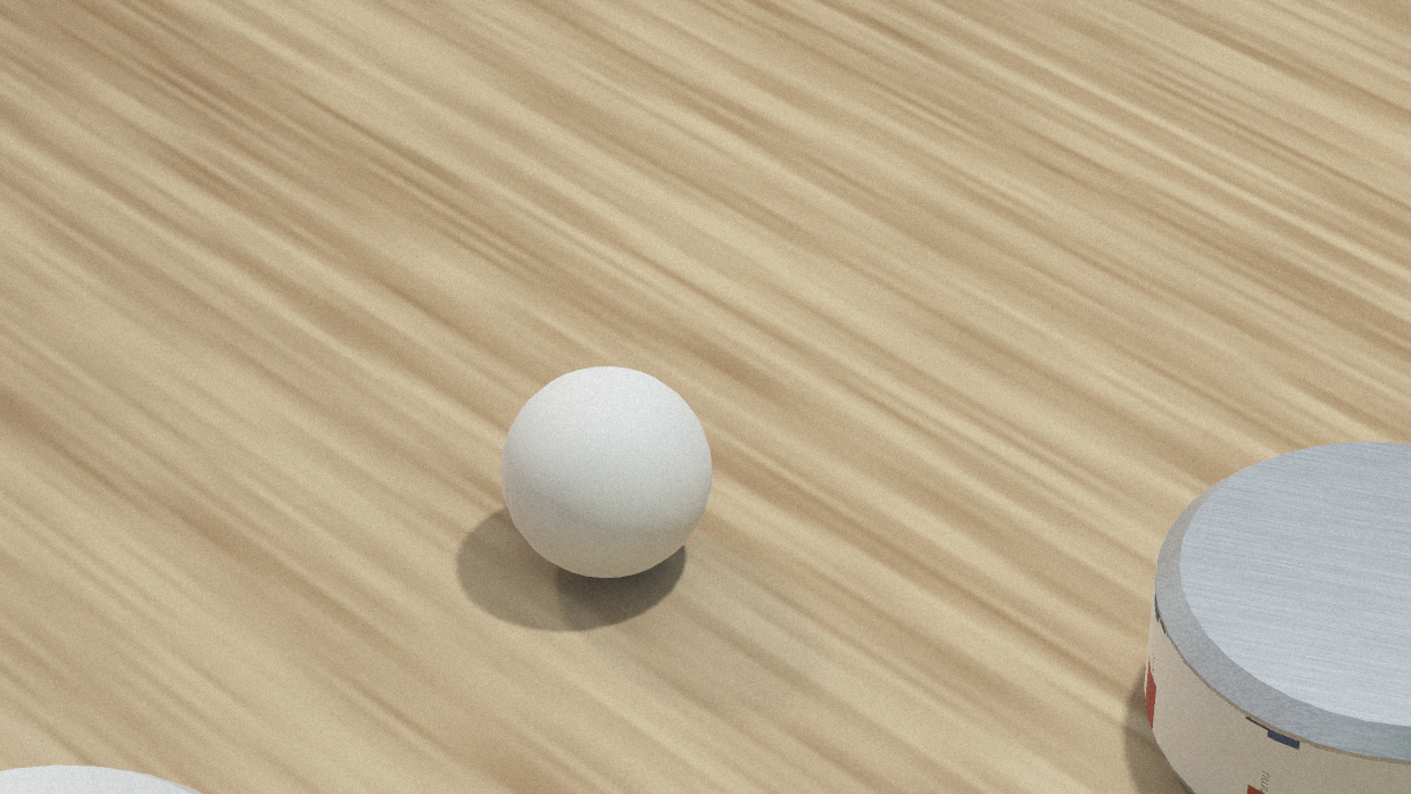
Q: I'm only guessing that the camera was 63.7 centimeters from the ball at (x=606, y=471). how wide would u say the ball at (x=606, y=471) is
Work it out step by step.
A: Depth ≈ 64.9 cm
Edge pixels: (501, 472), (711, 472)
Size in the image = 711 - 501 = 210 px
Focal length ≈ 3490 px
True size = depth · size in the image / focal length = 64.9 · 210 / 3490 = 3.9 cm
